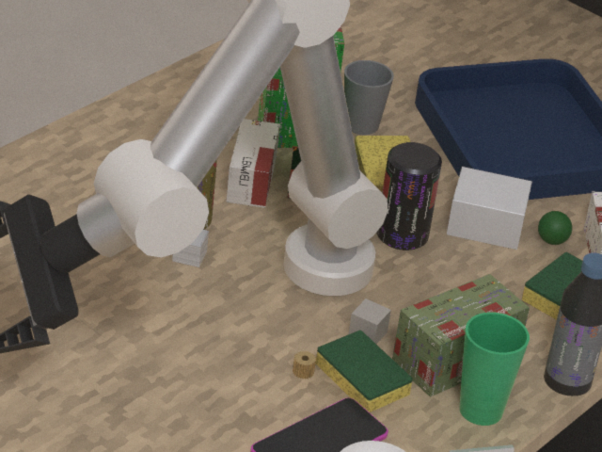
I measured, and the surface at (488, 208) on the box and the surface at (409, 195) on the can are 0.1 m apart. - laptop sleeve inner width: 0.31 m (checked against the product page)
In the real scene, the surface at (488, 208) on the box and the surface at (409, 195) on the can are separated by 0.1 m, point to point.
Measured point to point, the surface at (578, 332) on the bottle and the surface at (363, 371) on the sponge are 0.2 m apart.
